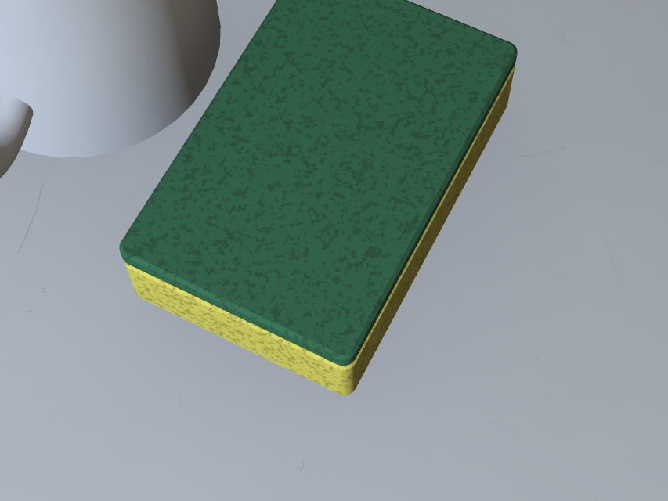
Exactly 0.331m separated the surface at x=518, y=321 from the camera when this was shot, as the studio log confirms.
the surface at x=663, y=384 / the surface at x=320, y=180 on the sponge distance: 0.097m
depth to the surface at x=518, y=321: 0.331m
